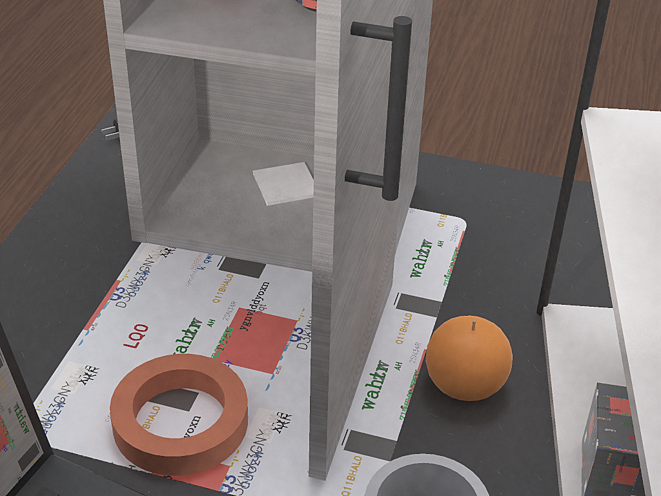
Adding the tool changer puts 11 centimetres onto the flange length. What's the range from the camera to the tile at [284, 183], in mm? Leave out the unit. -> 1157
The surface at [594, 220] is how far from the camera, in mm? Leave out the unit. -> 1155
